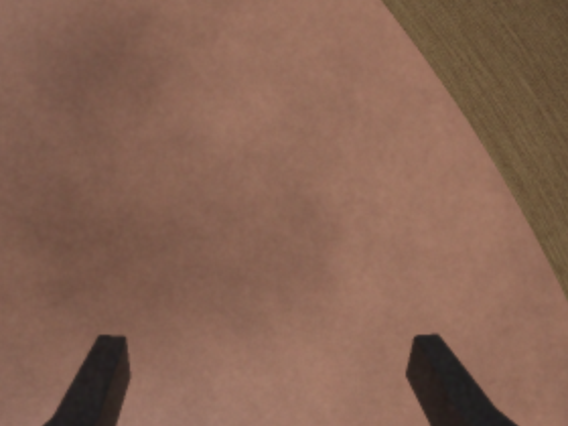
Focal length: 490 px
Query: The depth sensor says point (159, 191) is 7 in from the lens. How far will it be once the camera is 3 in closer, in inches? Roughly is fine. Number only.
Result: 4
